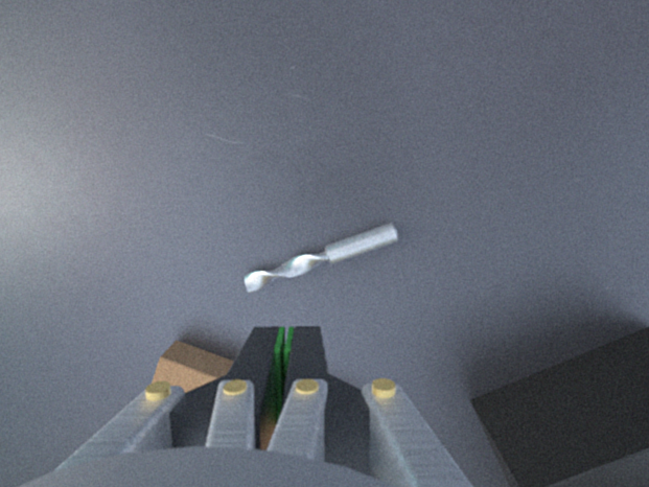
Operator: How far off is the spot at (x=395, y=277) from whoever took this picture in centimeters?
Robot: 23.9
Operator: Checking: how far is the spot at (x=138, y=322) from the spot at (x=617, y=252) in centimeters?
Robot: 28.7
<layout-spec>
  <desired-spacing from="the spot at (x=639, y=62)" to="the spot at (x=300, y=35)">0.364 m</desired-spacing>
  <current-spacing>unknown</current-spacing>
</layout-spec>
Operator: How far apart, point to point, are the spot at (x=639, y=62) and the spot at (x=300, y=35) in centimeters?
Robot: 18
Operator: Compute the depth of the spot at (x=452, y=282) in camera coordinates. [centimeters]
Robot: 23.9
